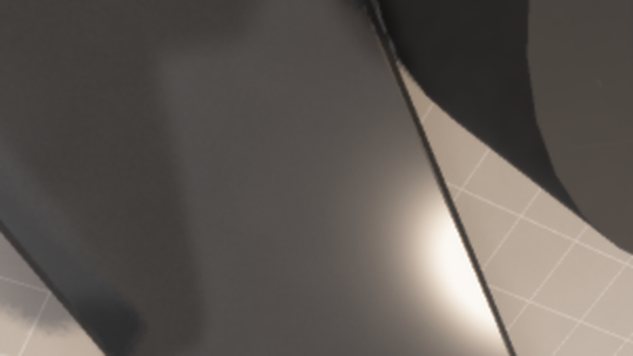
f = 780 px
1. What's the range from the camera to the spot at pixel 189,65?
The depth is 0.124 m.
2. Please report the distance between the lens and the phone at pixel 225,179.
Somewhere near 0.134 m.
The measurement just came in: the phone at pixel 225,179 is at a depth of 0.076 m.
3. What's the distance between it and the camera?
It's 0.076 m away.
